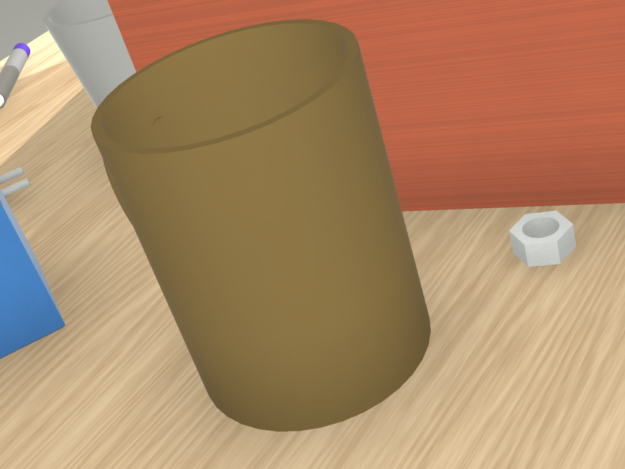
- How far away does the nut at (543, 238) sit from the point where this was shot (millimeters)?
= 328
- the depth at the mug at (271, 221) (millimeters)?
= 253
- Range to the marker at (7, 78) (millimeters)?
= 651
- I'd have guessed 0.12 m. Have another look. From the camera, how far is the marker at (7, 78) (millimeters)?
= 651
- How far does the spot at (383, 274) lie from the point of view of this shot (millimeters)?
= 281
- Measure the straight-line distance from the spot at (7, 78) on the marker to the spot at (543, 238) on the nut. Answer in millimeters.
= 455
